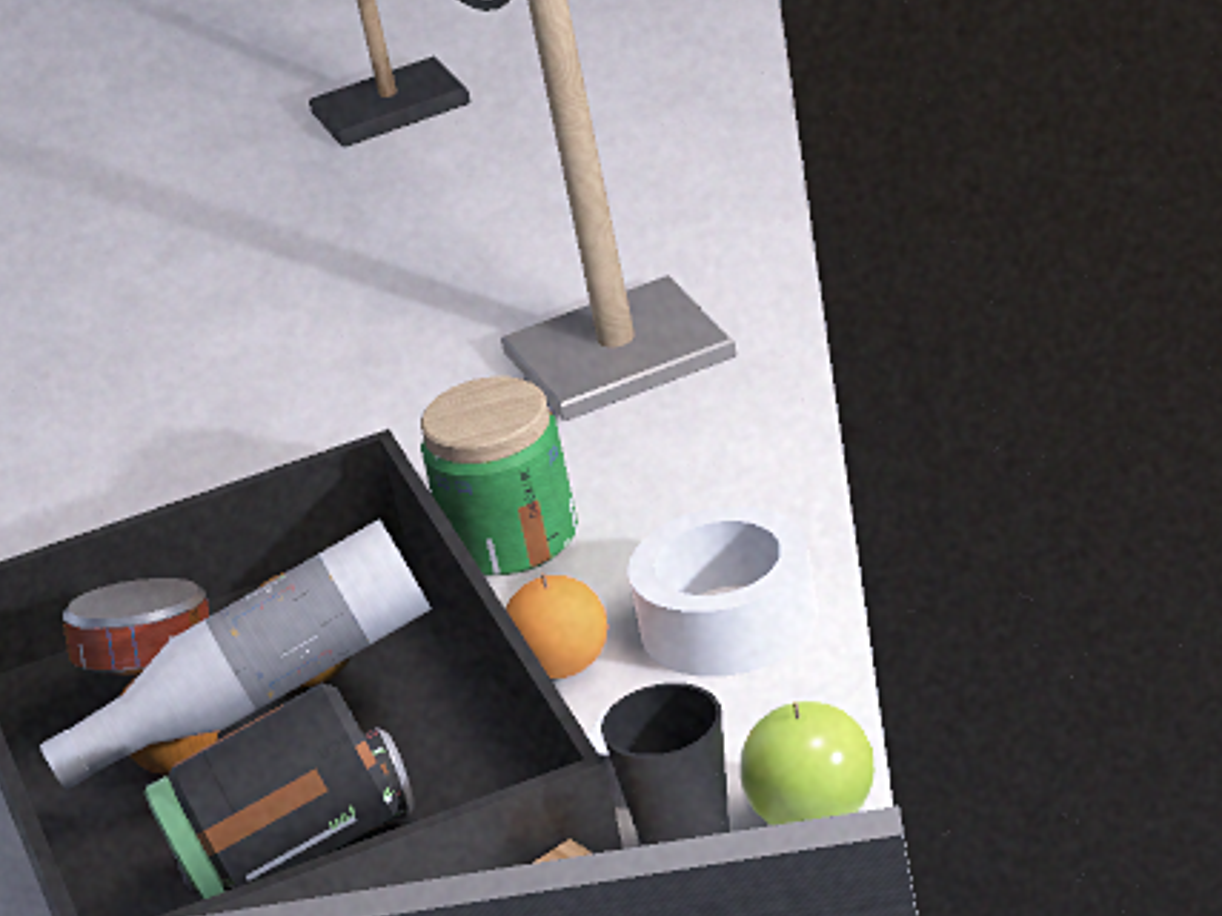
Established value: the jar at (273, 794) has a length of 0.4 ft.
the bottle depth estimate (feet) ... 7.5
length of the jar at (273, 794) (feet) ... 0.4
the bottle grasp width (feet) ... 0.2
